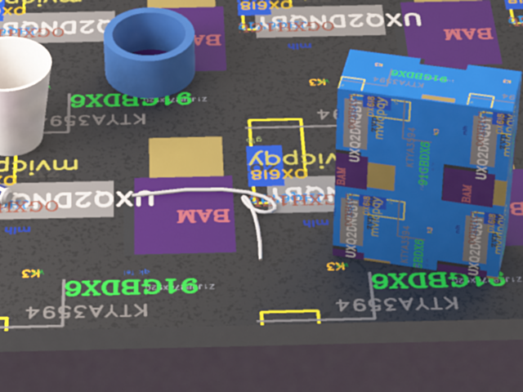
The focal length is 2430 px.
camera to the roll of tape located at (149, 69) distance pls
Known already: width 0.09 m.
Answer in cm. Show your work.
Actual size = 9.0 cm, as given
Edges: (105, 53), (194, 51)
Size in pixels = √((194 − 105)² + (53 − 51)²) = 89 px
Depth = focal length × actual size / size in pixels = 2430 × 9.0 / 89 = 245.7 cm
